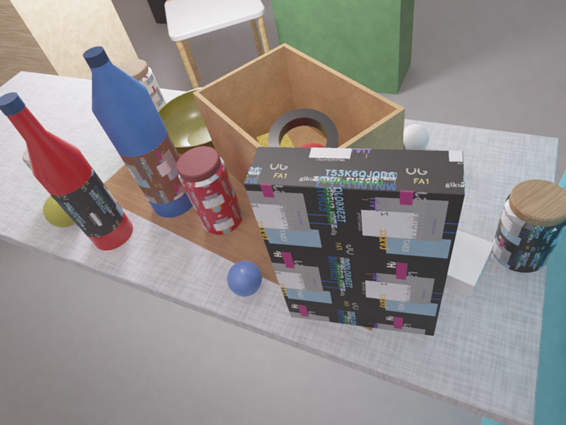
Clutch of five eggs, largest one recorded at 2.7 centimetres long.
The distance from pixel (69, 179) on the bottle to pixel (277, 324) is 38 centimetres.
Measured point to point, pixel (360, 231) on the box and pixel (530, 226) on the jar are 25 centimetres apart.
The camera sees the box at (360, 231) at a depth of 42 centimetres.
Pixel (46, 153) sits 61 centimetres from the camera.
